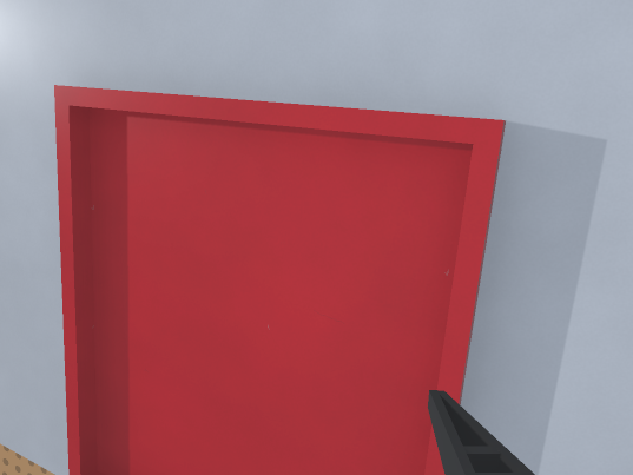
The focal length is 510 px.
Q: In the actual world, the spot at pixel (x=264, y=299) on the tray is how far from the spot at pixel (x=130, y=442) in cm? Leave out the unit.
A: 10.7
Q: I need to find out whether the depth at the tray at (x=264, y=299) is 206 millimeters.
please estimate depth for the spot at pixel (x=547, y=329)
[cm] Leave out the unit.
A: 16.2
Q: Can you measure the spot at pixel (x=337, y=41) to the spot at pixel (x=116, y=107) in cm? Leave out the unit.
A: 8.7
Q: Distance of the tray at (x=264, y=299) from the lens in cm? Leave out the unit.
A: 19.7
